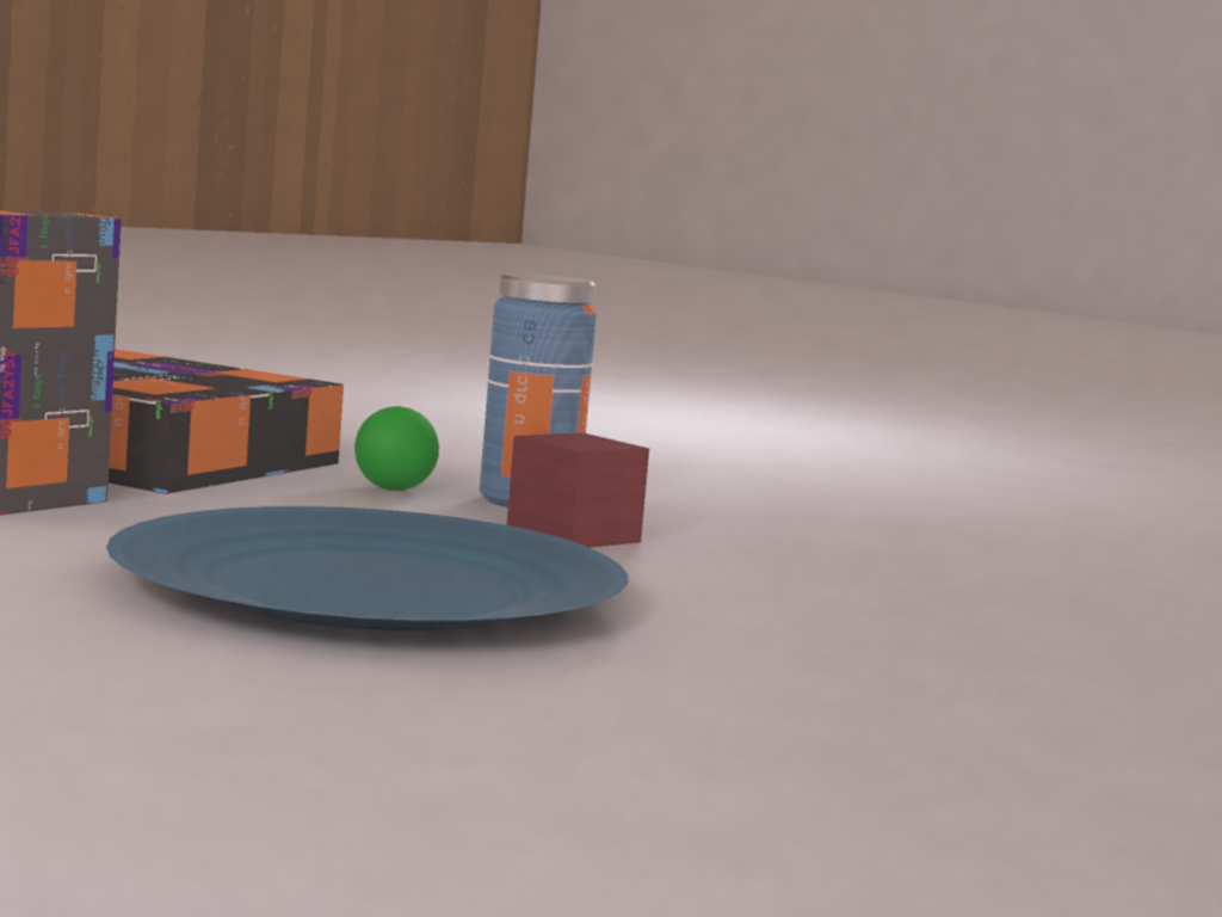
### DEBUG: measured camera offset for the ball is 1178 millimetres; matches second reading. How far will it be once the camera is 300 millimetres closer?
878 millimetres

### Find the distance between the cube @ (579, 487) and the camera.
1069 millimetres

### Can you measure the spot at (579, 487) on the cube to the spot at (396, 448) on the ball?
159 millimetres

